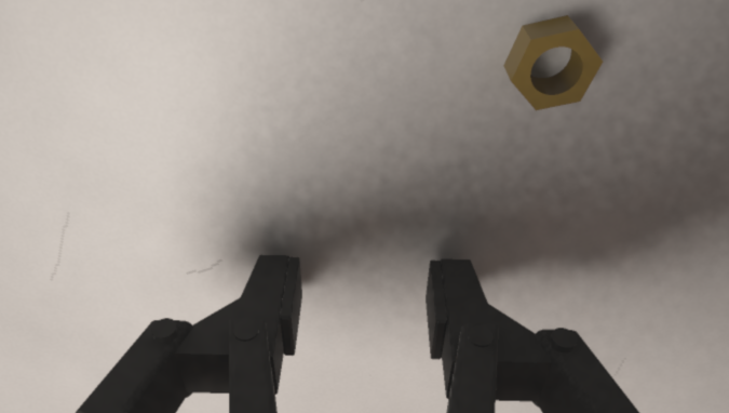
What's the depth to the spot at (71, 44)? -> Around 3.9 inches.
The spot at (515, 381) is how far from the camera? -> Around 4.3 inches.
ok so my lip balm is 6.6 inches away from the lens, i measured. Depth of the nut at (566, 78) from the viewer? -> Around 3.9 inches.
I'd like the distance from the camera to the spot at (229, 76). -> Around 4.1 inches.
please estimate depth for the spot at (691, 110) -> Around 4.2 inches.
